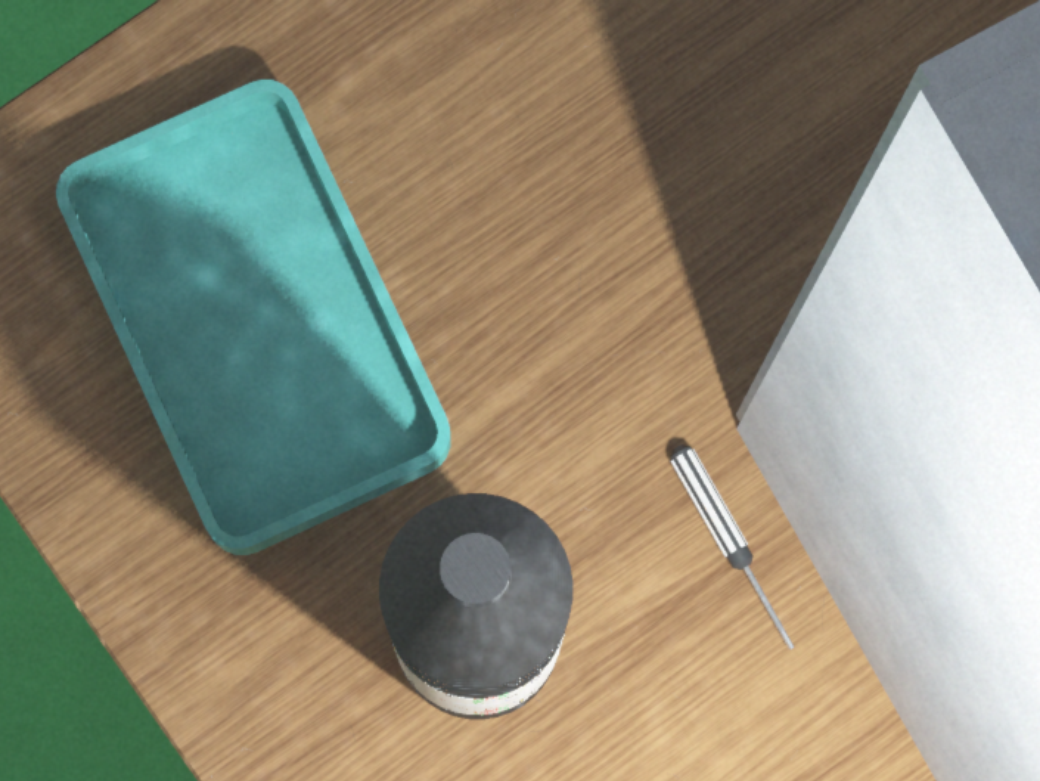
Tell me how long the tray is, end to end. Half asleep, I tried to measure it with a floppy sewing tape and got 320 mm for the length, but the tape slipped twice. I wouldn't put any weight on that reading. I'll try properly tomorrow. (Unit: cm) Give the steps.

Depth ≈ 142.6 cm
Opposite edges: (166, 121), (343, 511)
Apparent size = √((343 − 166)² + (511 − 121)²) = 428 px
Focal length ≈ 2650 px
Real size = depth × apparent size / focal length = 142.6 × 428 / 2650 = 23.0 cm
